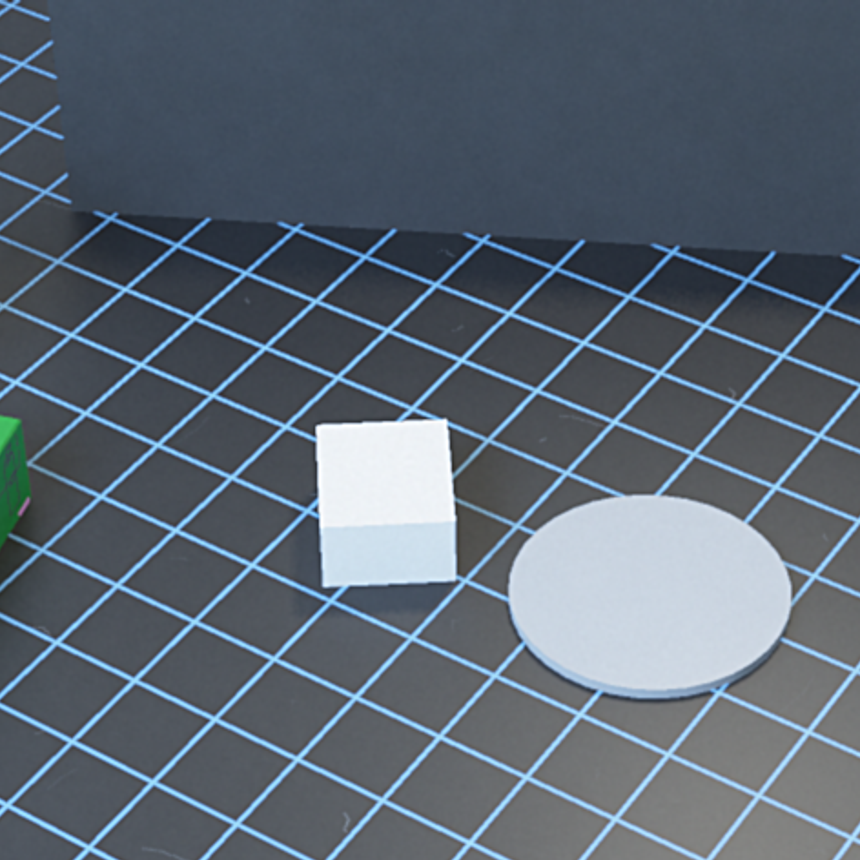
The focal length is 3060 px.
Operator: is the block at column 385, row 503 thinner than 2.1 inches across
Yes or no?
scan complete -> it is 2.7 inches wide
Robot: no
